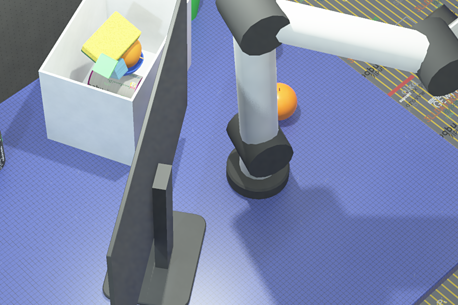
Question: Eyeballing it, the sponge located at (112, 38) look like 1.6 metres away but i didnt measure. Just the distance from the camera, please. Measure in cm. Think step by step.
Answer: Real size ~ 11.3 cm
Edges: (92, 61), (129, 22)
Size in pixels = sqrt((129 - 92)**2 + (61 - 22)**2) = 54 px
Focal length ~ 1380 px
Depth = focal length * real size / size in pixels = 1380 * 11.3 / 54 = 288.8 cm
